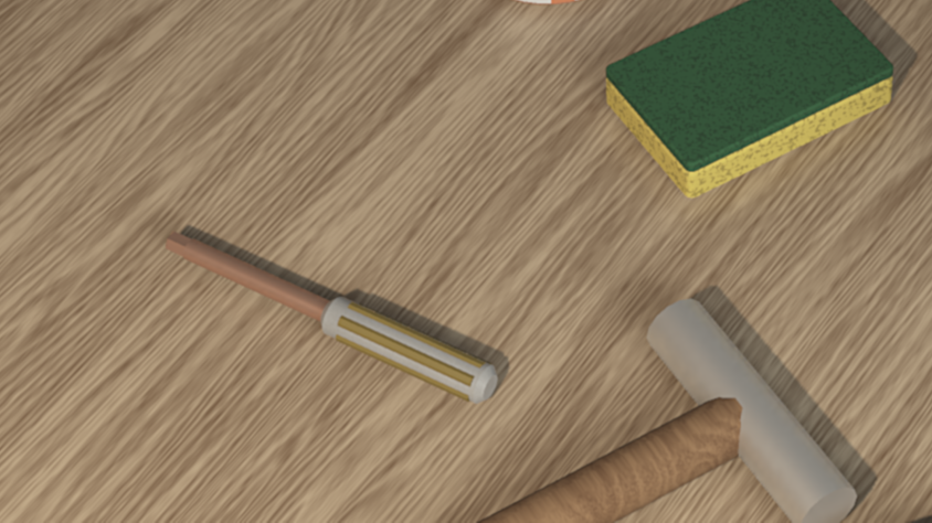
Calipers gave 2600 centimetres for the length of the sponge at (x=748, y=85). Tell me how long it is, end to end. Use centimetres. It looks closer to 11.4 centimetres, so I'd double-check that 2600 centimetres.
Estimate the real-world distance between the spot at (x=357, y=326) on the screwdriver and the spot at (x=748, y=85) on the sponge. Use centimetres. around 20.9 centimetres
